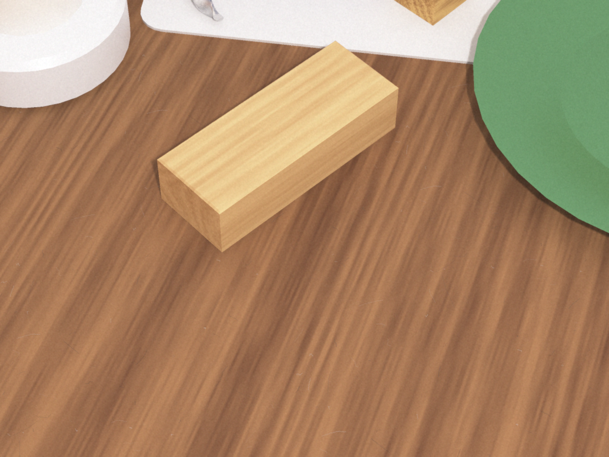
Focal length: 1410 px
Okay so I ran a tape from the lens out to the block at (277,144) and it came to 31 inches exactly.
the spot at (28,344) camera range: 29 inches.
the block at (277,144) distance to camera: 31 inches.
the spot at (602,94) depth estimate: 34 inches.
